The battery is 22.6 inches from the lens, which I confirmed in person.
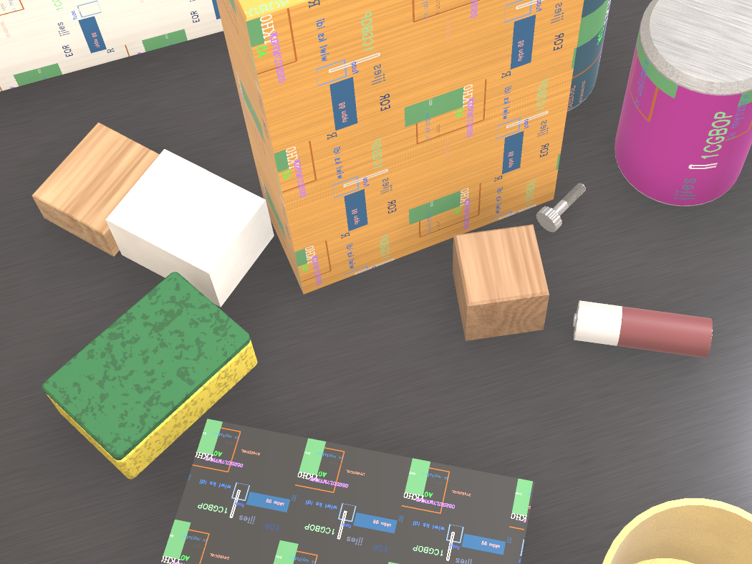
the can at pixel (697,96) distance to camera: 21.5 inches
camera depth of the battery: 22.6 inches
